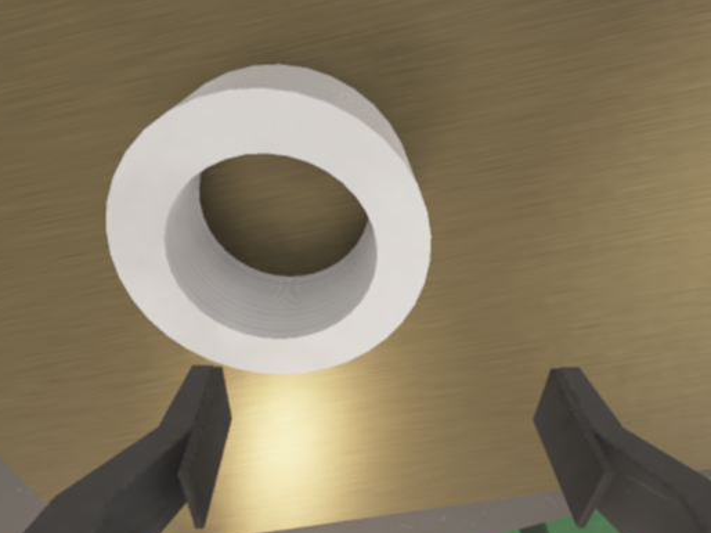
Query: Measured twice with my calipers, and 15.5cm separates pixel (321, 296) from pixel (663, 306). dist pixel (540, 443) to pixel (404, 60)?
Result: 21.2cm.
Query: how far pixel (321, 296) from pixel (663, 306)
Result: 15.5cm.
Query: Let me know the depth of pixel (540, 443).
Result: 25.5cm.
